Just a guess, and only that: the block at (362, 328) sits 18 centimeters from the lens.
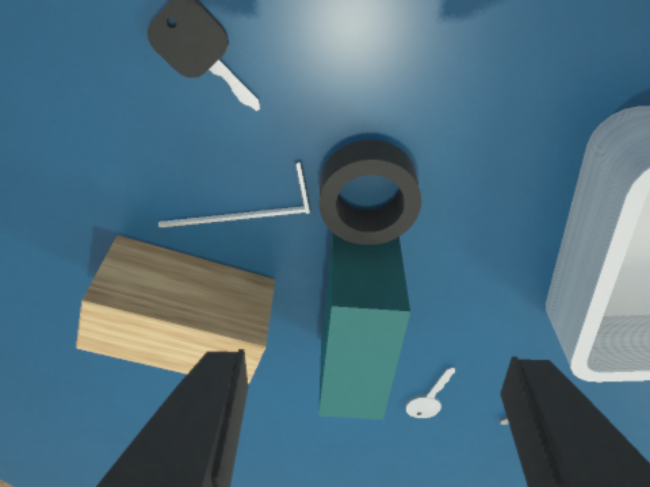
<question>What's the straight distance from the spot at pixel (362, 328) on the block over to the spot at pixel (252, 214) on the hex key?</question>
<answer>8.1 centimeters.</answer>
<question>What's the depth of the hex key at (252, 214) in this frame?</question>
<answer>27 centimeters.</answer>
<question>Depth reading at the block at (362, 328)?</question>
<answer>24.3 centimeters.</answer>
